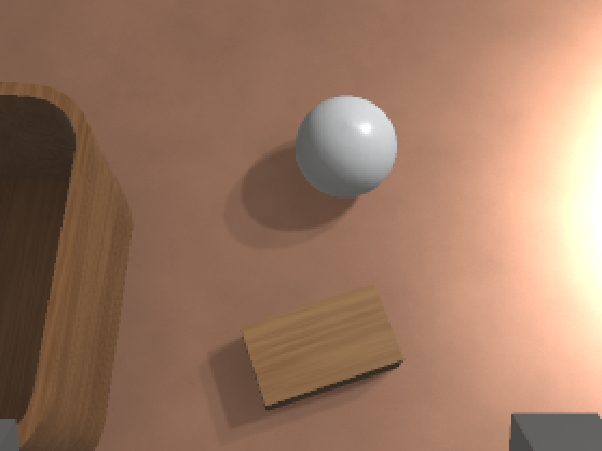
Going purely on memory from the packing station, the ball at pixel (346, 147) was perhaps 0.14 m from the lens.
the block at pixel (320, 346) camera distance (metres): 0.34
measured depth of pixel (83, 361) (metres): 0.3
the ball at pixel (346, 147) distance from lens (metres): 0.34
